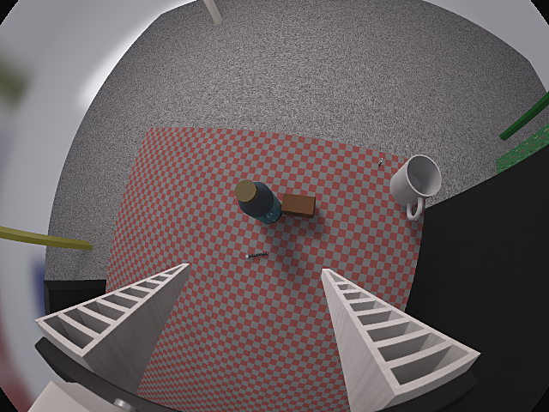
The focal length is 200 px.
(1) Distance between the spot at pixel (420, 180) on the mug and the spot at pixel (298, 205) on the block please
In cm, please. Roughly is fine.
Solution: 26 cm.
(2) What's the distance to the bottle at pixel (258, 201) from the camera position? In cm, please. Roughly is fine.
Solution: 28 cm.
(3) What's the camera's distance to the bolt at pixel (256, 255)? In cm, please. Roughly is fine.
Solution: 38 cm.
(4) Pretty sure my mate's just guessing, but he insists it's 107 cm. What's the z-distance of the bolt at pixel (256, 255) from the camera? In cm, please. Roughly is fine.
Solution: 38 cm.
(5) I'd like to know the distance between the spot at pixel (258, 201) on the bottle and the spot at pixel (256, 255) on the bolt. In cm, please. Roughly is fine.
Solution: 14 cm.
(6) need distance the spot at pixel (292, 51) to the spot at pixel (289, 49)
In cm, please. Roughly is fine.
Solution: 6 cm.
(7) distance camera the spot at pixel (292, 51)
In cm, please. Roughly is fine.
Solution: 166 cm.
